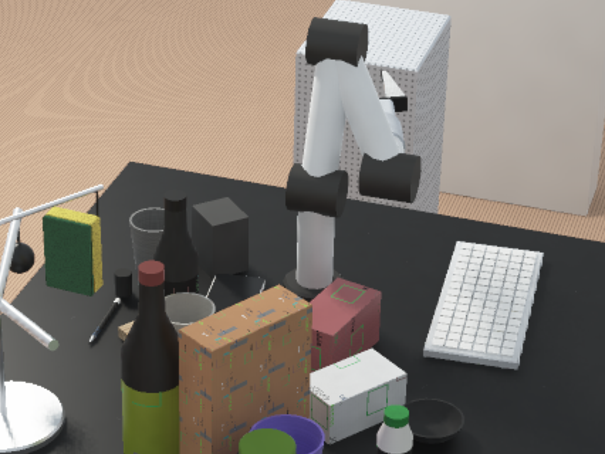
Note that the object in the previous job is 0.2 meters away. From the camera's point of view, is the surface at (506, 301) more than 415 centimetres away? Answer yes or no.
no

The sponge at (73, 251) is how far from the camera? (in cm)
about 234 centimetres

